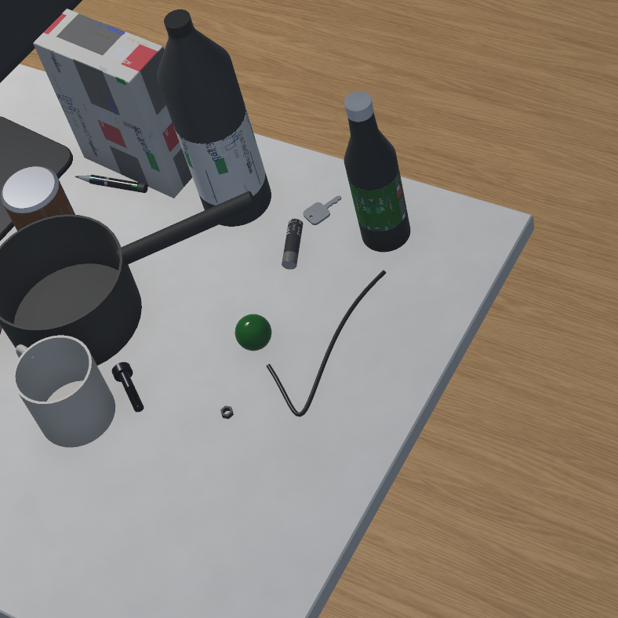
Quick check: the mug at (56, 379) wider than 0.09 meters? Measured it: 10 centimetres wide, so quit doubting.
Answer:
yep
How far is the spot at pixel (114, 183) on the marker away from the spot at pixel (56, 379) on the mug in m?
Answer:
0.35 meters
